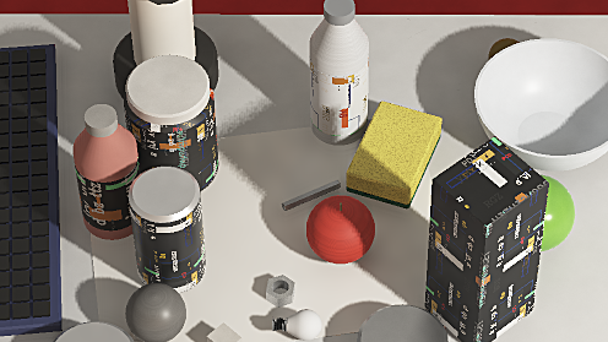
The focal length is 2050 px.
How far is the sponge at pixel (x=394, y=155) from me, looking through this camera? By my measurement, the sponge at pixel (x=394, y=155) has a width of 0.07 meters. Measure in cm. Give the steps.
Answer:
True size = 7.0 cm, as given
Endpoints: (362, 140), (426, 168)
Size in the image = sqrt((426 - 362)**2 + (168 - 140)**2) = 70 px
Depth = focal length * true size / size in the image = 2050 * 7.0 / 70 = 205.0 cm
